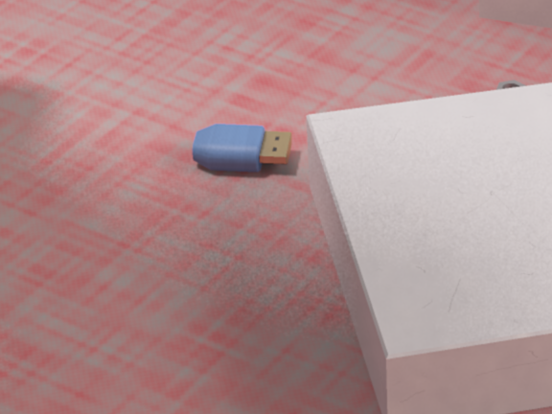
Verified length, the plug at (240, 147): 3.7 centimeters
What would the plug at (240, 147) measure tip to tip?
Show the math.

Real size ~ 3.7 cm (your figure)
No estimate is needed, so the answer is 3.7 cm.
